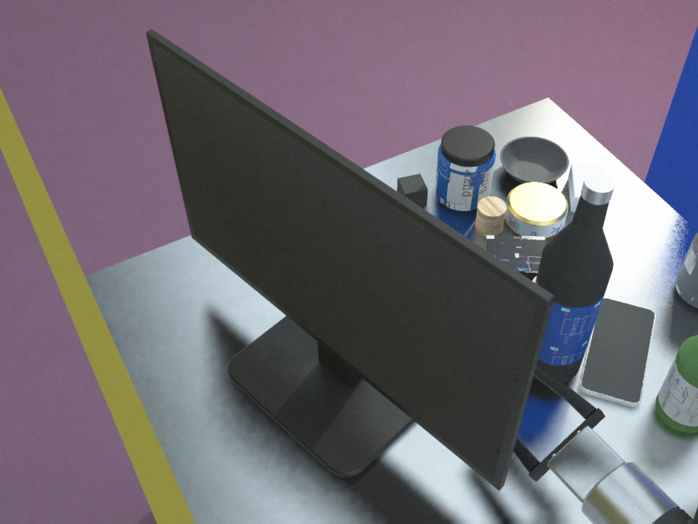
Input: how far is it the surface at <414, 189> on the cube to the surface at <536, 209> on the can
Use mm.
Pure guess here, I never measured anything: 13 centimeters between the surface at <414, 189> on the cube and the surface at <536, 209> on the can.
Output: 172 millimetres
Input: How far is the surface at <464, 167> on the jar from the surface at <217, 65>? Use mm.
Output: 1648 millimetres
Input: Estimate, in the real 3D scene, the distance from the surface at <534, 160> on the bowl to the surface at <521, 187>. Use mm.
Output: 102 millimetres
